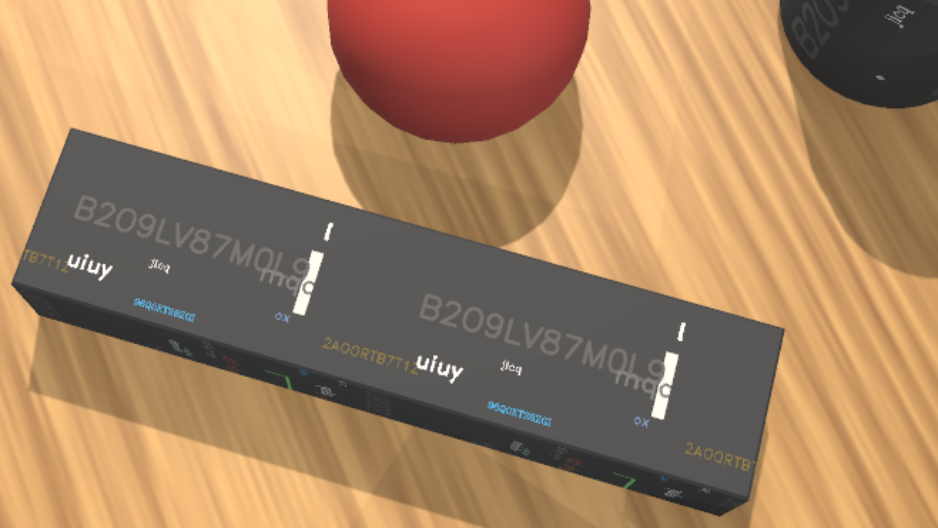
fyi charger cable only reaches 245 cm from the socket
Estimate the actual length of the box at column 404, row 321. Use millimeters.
It's about 200 mm long.
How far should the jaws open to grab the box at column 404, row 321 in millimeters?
That'd be about 52 mm.
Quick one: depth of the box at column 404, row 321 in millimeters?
Somewhere near 411 mm.
